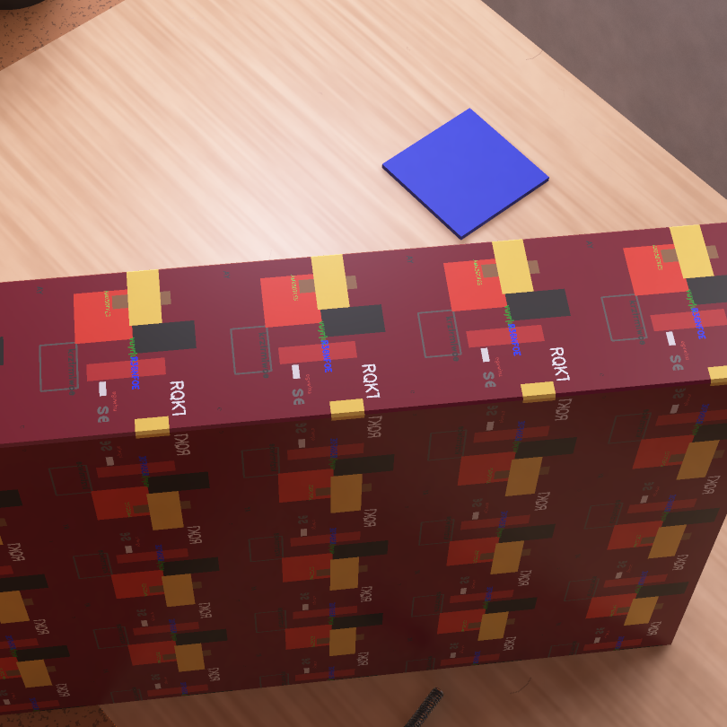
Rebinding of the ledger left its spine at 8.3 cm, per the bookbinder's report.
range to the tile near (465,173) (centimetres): 75
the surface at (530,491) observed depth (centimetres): 51
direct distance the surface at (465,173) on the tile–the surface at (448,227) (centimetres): 3
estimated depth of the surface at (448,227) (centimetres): 74
